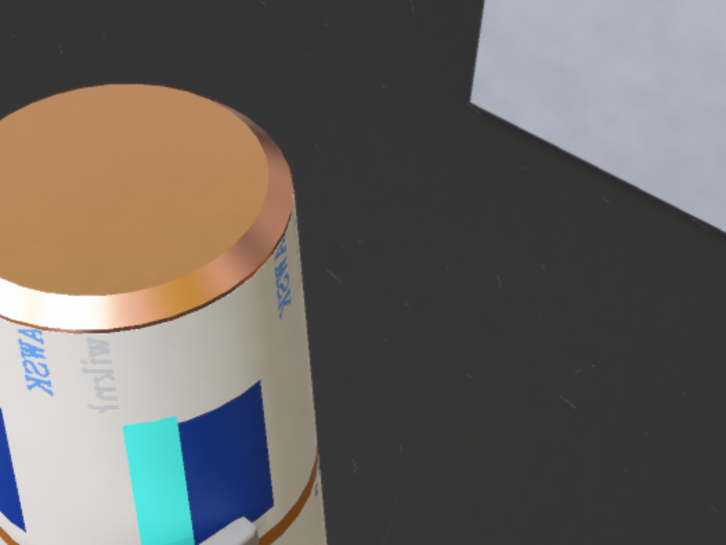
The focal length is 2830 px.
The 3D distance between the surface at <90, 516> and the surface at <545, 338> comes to 114.1 centimeters.
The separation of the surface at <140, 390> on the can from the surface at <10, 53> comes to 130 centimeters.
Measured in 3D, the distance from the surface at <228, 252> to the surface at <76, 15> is 132.3 centimeters.
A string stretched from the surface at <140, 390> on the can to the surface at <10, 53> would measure 130 centimeters.
